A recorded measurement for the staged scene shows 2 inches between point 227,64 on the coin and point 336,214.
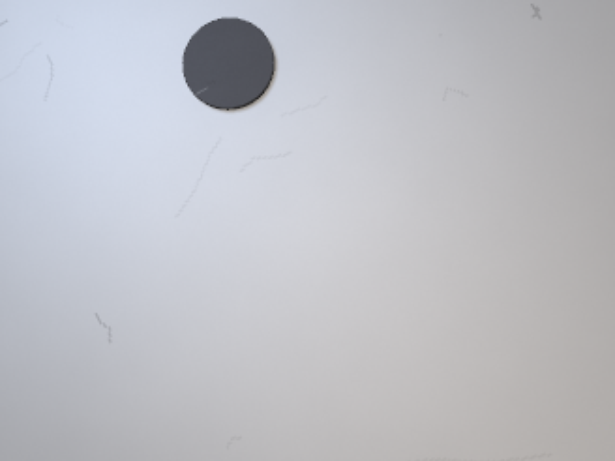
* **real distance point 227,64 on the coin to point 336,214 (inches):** 2
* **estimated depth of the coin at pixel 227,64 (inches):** 10
